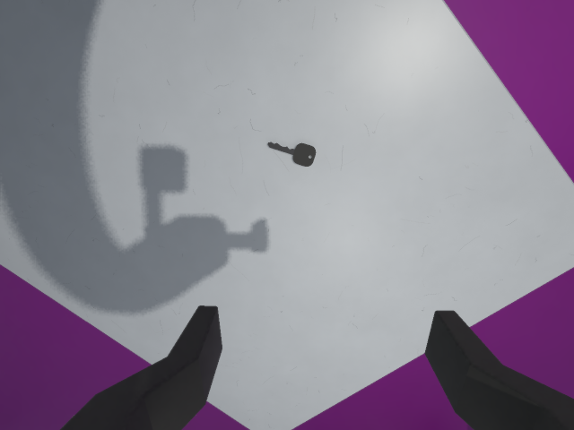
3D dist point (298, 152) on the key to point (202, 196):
12.3 cm
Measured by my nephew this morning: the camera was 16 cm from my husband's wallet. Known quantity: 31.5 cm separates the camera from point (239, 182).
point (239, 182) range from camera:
31.5 cm
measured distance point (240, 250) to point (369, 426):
175.6 cm
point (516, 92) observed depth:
90.1 cm
